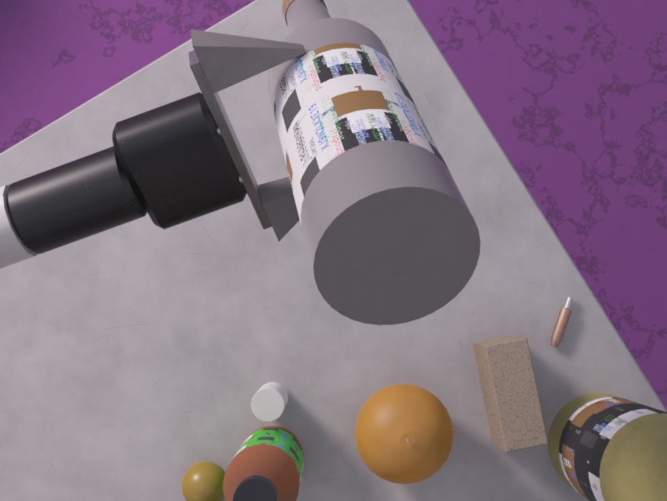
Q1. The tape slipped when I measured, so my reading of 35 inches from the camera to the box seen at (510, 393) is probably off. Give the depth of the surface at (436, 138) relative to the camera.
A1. about 32.2 inches

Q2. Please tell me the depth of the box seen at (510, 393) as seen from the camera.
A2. about 29.1 inches

